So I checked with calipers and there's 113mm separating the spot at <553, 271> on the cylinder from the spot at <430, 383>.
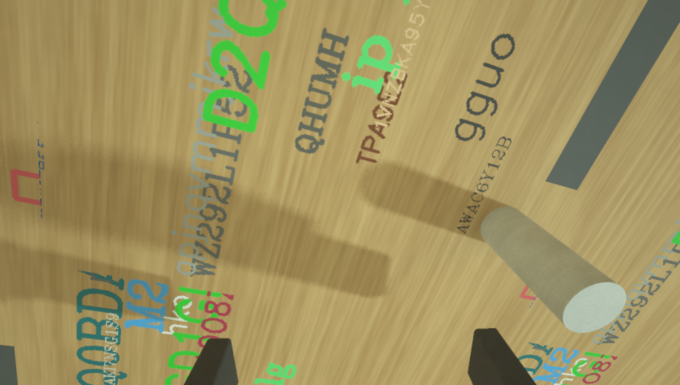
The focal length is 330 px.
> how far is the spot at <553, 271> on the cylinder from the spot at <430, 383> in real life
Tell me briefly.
Straight line: 113mm.
